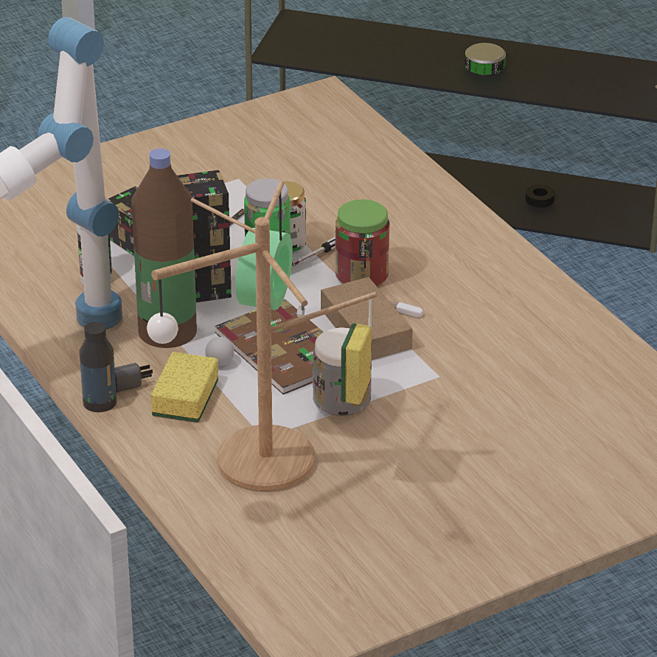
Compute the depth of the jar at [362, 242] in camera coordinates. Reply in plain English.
About 366cm from the camera.
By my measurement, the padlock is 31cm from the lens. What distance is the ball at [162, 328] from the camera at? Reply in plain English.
The ball at [162, 328] sits about 309cm away.
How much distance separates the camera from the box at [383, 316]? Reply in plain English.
359cm from the camera.
